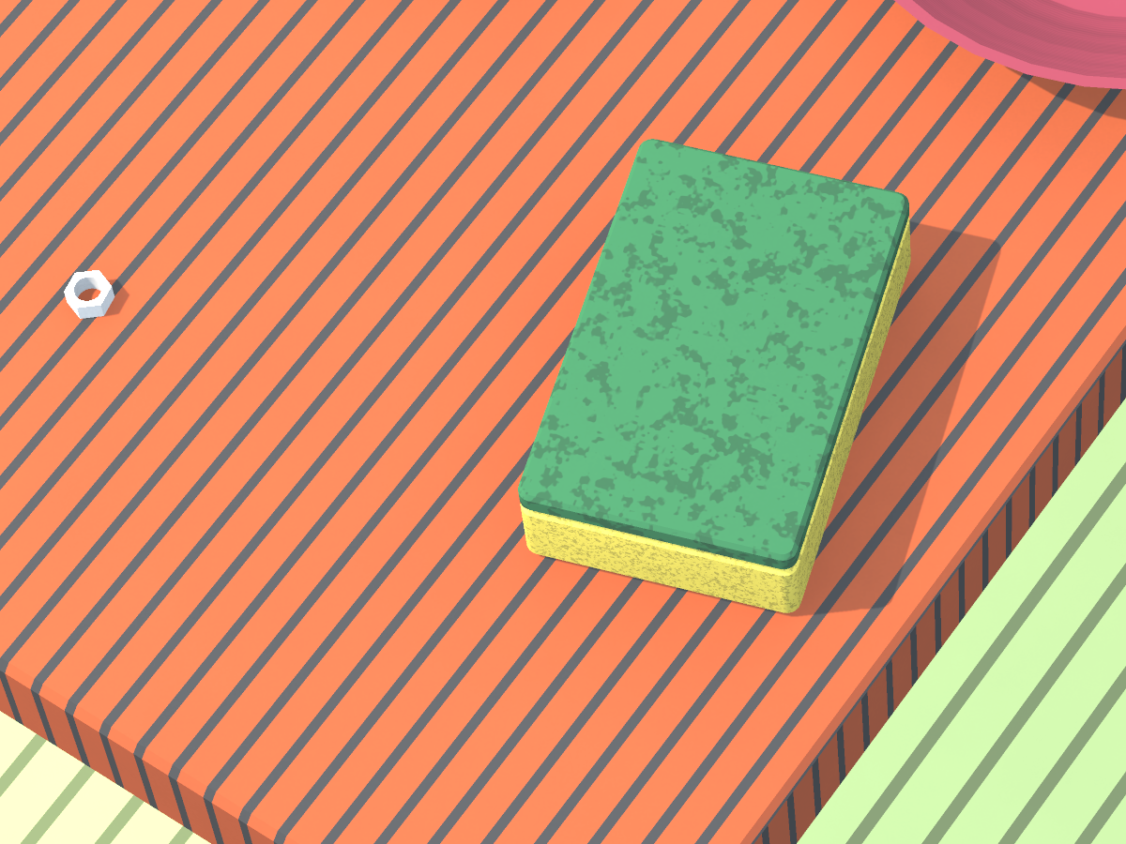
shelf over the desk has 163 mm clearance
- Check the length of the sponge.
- Approx. 100 mm.
